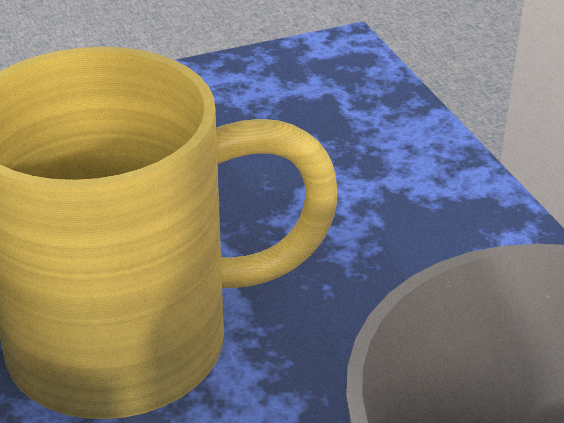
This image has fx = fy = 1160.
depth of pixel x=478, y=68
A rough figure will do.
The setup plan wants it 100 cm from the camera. 185 cm.
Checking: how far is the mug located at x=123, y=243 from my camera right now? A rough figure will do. 31 cm.
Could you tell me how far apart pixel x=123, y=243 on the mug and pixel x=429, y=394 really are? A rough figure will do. 9 cm.
